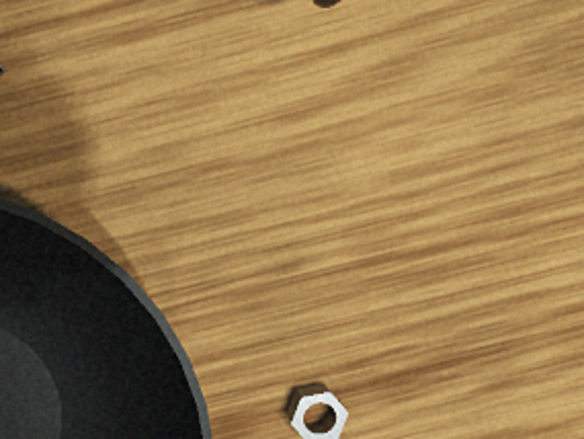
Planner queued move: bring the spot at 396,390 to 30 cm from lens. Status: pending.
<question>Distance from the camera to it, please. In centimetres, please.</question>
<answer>32.1 centimeters.</answer>
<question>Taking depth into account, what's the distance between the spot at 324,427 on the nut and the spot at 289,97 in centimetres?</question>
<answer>12.7 centimeters.</answer>
